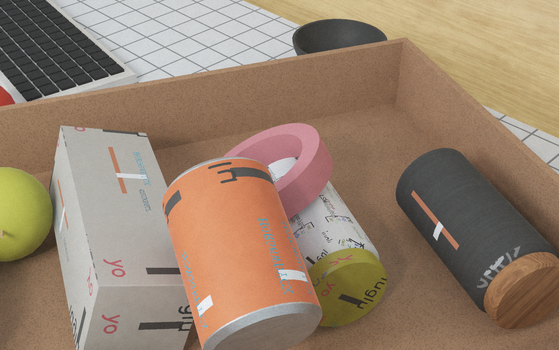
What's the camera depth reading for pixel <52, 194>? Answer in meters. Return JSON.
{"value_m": 0.606}
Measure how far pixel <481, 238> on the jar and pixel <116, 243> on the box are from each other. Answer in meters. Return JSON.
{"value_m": 0.254}
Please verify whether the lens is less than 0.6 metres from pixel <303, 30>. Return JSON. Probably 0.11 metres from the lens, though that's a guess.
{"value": false}
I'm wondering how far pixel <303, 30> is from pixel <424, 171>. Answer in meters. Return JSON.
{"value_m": 0.327}
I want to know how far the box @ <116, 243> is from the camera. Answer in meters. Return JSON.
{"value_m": 0.489}
